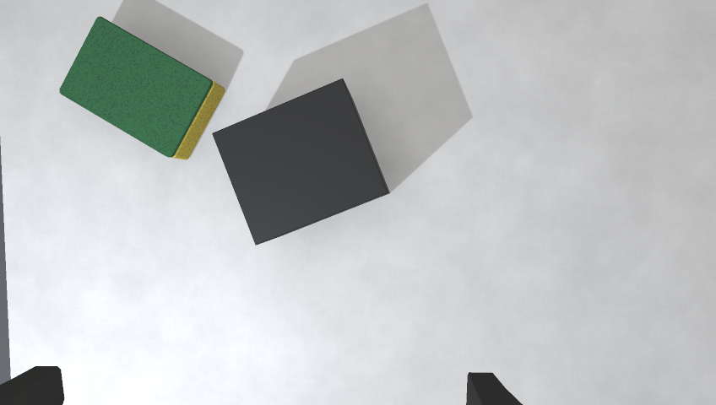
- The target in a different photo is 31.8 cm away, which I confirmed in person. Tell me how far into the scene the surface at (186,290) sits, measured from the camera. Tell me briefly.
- 40.4 cm, roughly.
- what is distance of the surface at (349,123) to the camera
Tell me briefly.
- 31.5 cm from the camera.
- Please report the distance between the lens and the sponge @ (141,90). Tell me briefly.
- 36.9 cm.
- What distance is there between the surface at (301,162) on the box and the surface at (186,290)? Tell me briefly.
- approx 17.6 cm
